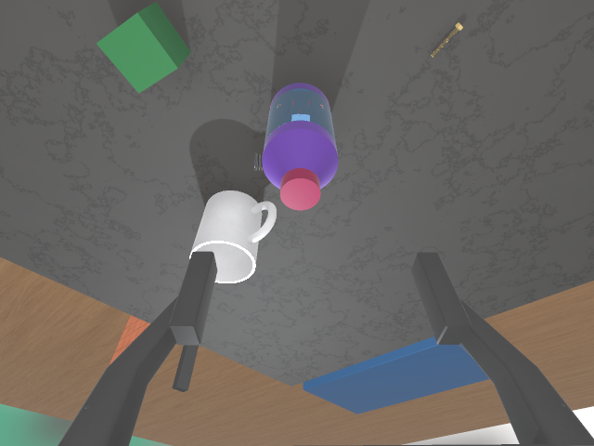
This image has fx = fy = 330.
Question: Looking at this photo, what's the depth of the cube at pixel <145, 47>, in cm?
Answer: 26.1

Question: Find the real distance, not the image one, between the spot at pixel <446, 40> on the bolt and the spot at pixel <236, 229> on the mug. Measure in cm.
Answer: 27.3

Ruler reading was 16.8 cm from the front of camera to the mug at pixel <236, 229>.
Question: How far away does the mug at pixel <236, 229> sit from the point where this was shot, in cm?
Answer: 16.8

